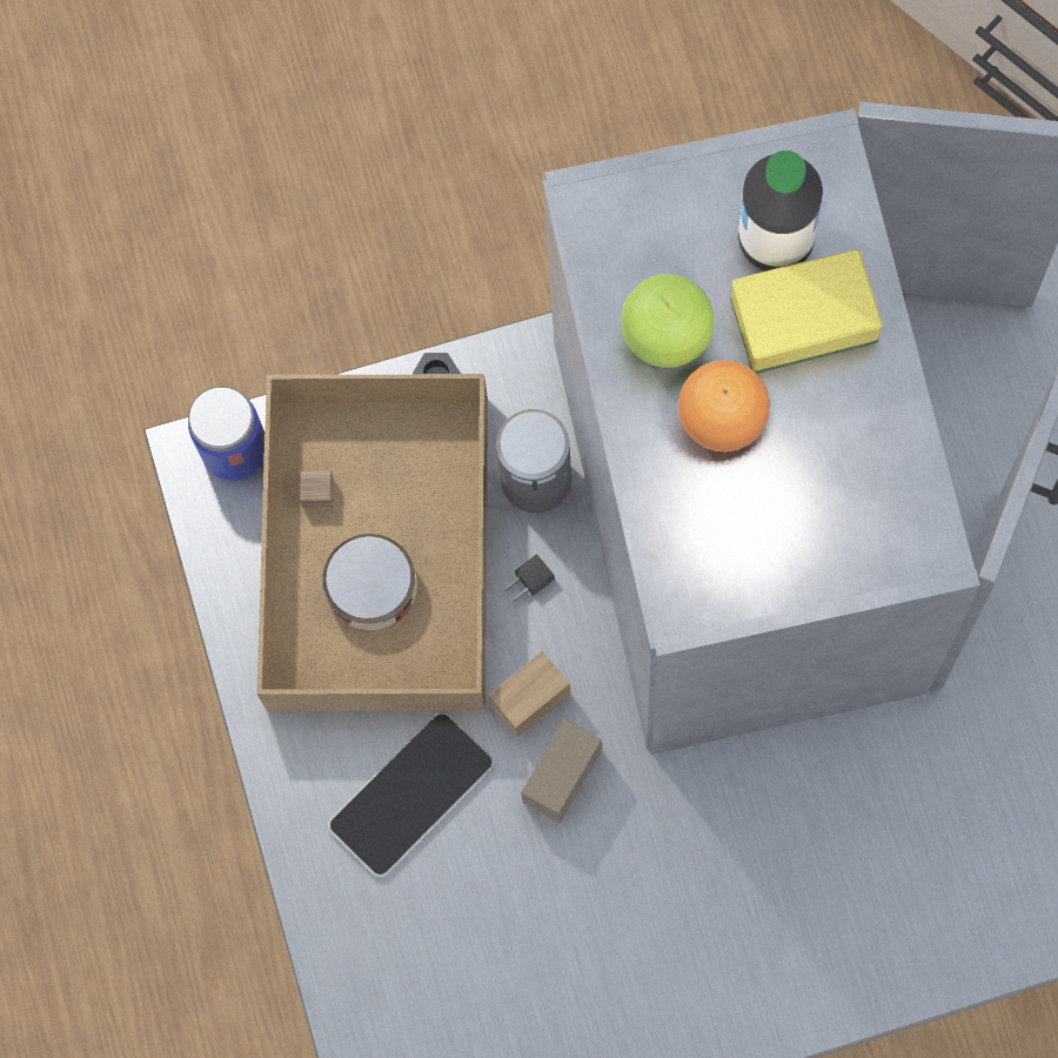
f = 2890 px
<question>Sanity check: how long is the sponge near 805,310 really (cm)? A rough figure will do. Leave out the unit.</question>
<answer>11</answer>
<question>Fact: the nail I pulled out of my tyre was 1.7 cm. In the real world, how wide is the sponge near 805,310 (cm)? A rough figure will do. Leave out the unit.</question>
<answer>7</answer>
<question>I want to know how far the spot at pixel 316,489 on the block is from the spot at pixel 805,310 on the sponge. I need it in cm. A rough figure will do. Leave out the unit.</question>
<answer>60</answer>
